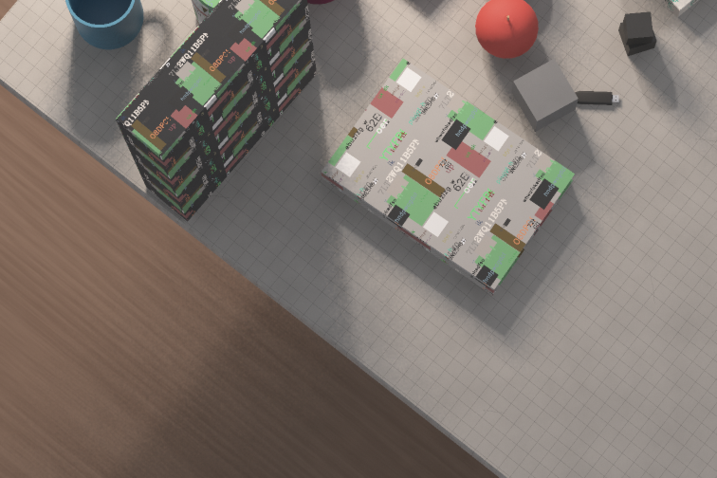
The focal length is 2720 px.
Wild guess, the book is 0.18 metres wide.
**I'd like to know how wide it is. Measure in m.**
Just about 0.15 metres.

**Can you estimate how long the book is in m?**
It comes to about 0.21 metres.

